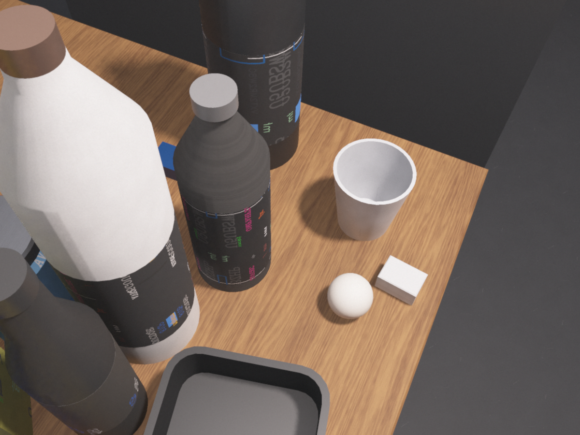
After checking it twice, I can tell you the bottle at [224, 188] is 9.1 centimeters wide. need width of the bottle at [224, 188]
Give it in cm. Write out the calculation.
True size = 9.1 cm (as stated)
So the width is 9.1 cm.
